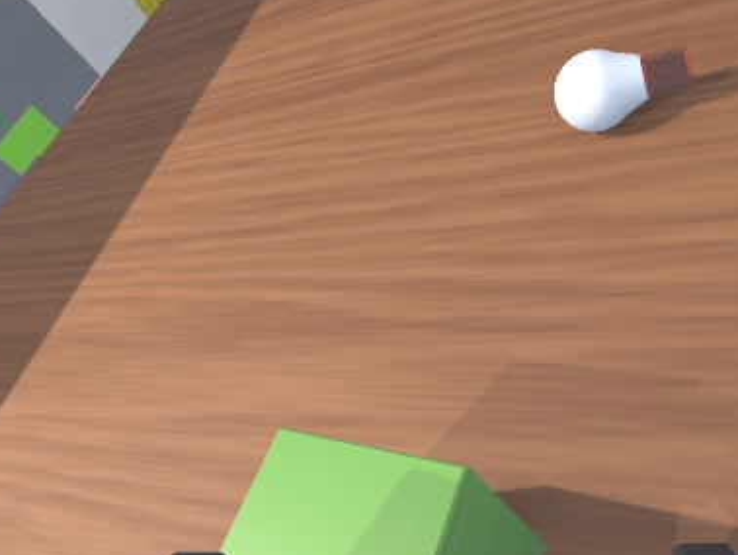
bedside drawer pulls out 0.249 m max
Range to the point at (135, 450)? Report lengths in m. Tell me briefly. Around 0.209 m.
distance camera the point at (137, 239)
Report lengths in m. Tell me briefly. 0.289 m.
